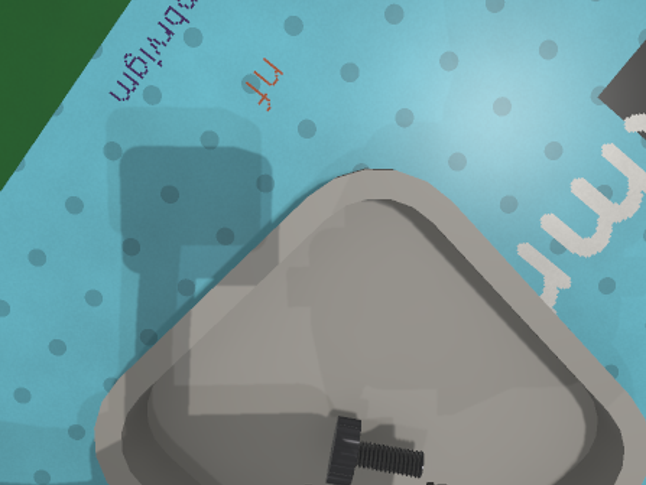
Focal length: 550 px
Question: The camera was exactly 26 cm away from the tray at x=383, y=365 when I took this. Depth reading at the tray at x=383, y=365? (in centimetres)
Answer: You said it's 26 cm.

